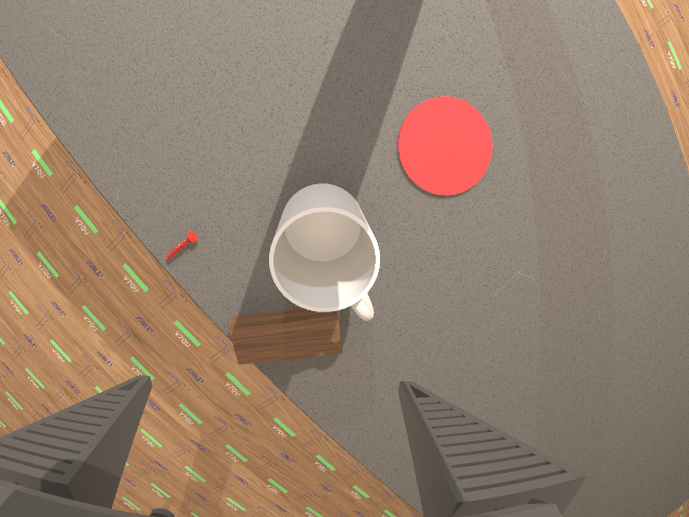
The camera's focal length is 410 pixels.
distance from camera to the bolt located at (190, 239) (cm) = 36
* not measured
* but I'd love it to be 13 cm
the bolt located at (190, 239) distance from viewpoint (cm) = 36
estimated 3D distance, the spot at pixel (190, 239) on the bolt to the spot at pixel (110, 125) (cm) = 14
